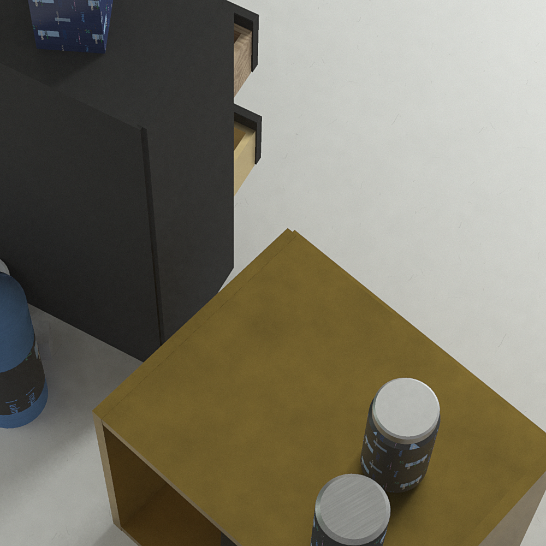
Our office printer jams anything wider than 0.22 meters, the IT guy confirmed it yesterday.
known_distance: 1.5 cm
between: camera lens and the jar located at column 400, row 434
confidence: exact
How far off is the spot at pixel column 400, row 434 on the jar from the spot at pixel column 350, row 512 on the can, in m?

roughly 0.08 meters

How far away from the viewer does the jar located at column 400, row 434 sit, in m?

I think there's been a mix-up: it looks like 1.46 meters, not 1.5 cm.

